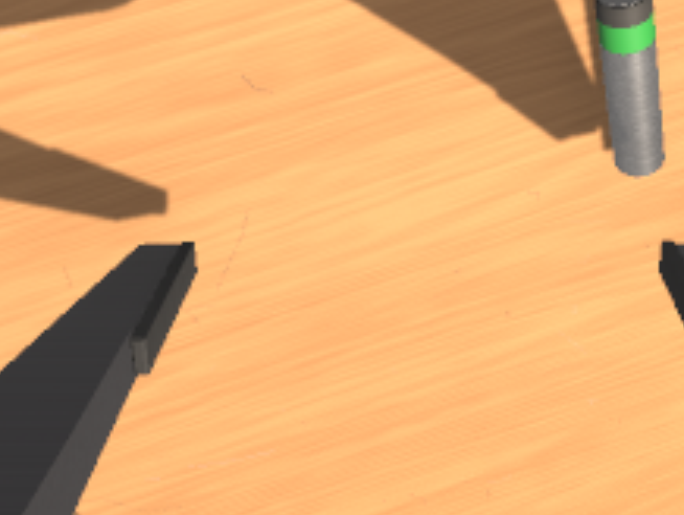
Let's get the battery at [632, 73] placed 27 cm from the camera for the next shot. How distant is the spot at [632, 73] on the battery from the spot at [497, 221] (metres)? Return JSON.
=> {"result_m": 0.049}
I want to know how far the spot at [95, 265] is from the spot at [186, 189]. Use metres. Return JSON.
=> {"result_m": 0.026}
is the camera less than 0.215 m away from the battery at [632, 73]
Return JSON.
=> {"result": true}
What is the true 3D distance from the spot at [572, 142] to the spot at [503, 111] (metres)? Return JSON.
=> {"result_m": 0.02}
